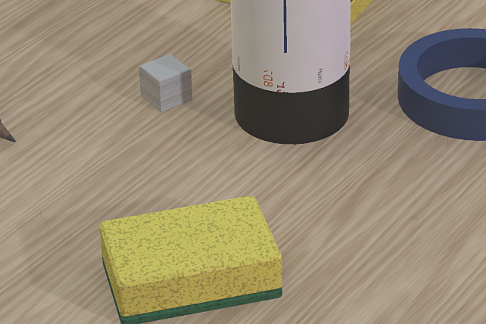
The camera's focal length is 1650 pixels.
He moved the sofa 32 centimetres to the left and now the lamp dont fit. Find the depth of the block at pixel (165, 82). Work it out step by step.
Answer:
True span ≈ 3.8 cm
Endpoints: (140, 92), (190, 73)
Span in pixels = sqrt((190 - 140)^2 + (92 - 73)^2) = 53 px
Depth = focal length * true span / span in pixels = 1650 * 3.8 / 53 = 118.3 cm
